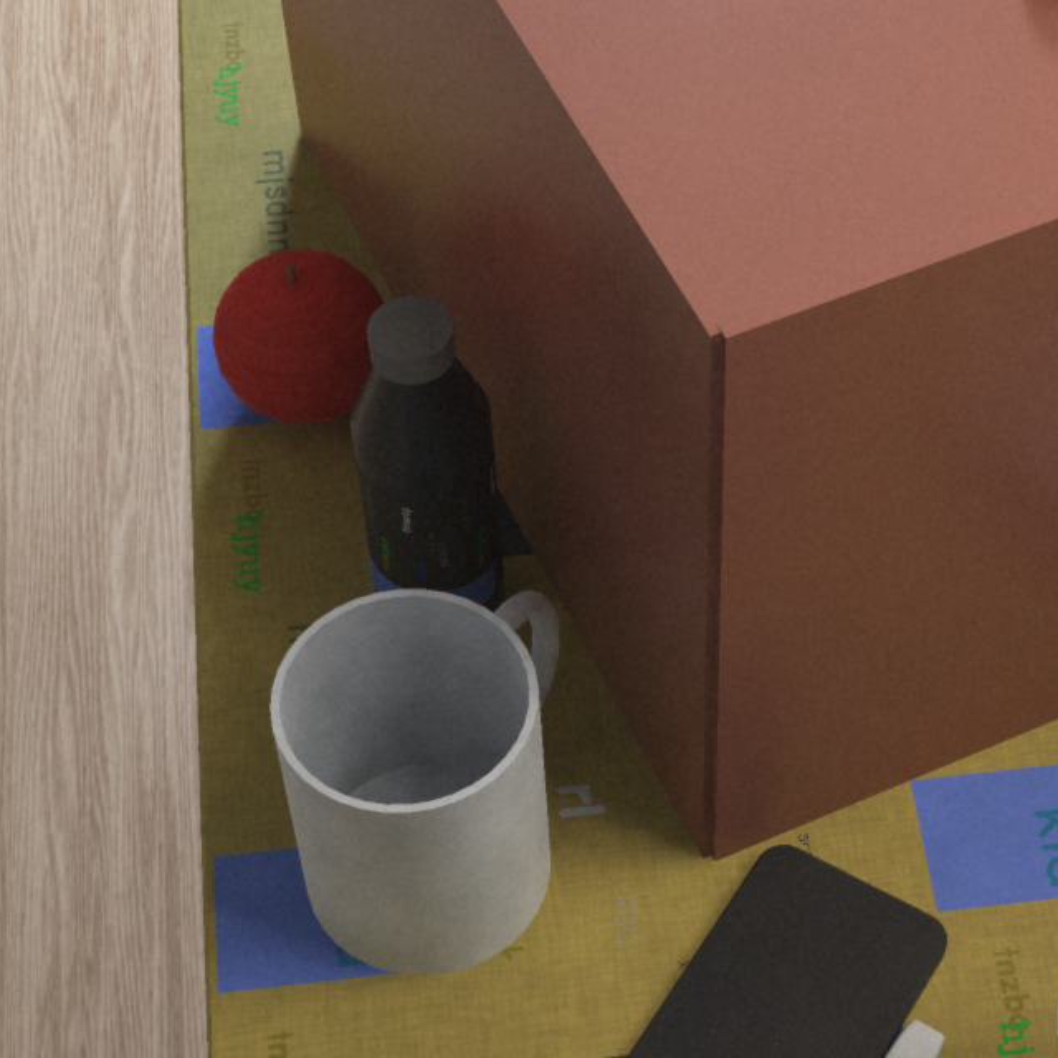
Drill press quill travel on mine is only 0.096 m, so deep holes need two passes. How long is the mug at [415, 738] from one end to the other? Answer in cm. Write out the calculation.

Depth ~ 97.5 cm
Edge pixels: (406, 974), (417, 589)
Span in the image = sqrt((417 - 406)**2 + (974 - 589)**2) = 385 px
Focal length ~ 2780 px
True span = depth * span in the image / focal length = 97.5 * 385 / 2780 = 13.5 cm
